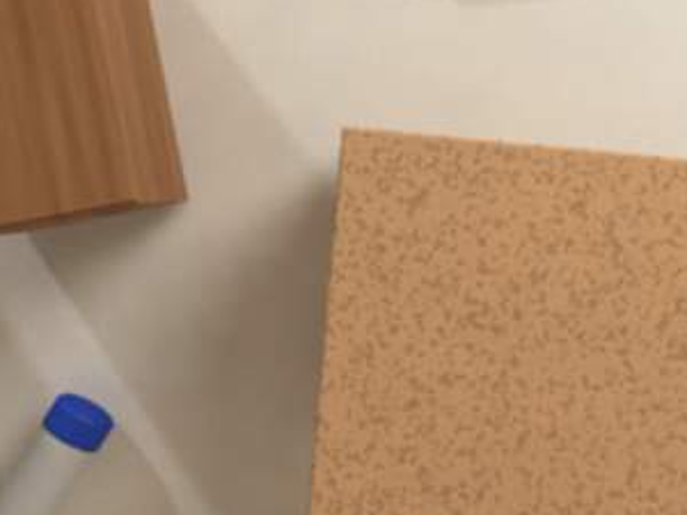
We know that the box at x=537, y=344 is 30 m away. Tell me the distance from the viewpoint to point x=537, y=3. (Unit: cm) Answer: 36.3 centimetres
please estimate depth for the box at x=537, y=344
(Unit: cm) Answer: About 30.2 centimetres, going by the photo. Is 30 m a typo?
